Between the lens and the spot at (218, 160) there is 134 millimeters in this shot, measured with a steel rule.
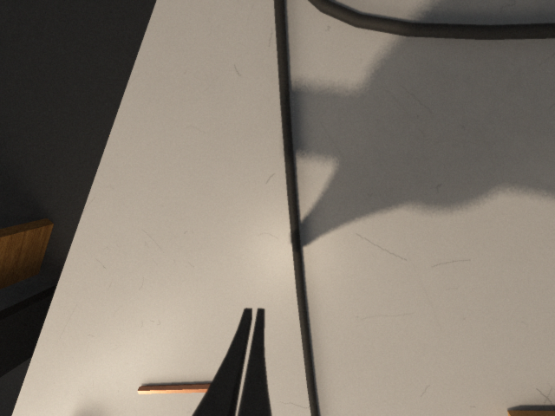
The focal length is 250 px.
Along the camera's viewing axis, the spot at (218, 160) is 134 millimeters out.
